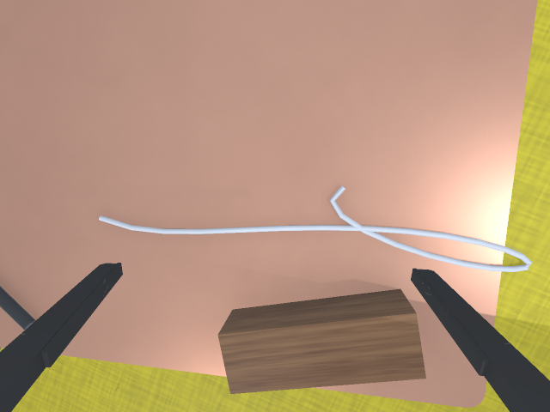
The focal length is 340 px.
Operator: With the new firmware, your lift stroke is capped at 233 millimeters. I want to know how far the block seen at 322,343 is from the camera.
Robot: 178 millimeters
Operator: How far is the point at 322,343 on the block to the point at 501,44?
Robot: 184 millimeters
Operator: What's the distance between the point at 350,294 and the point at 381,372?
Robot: 46 millimeters
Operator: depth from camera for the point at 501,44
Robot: 180 millimeters
